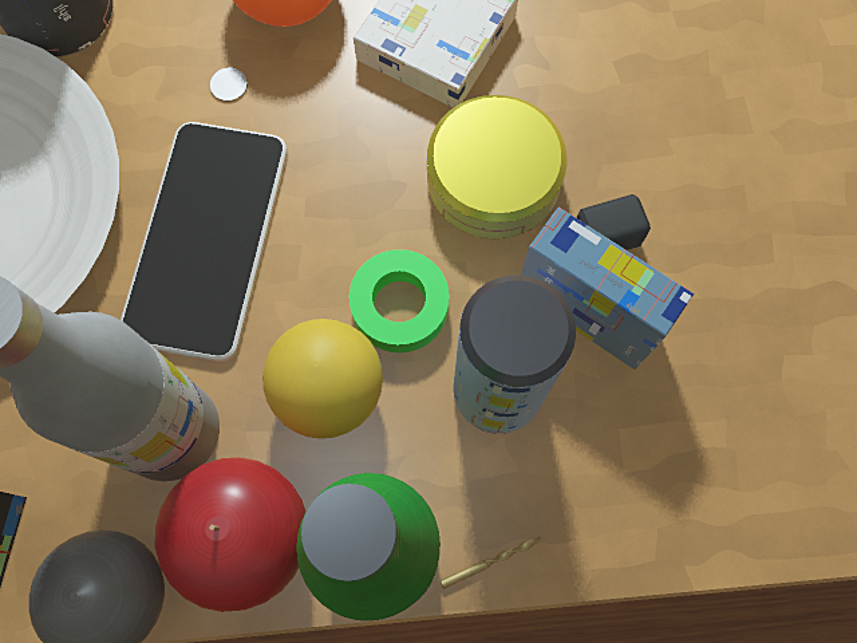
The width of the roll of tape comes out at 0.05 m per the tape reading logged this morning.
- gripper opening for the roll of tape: 0.05 m.
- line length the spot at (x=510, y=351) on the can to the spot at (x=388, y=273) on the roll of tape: 0.13 m.
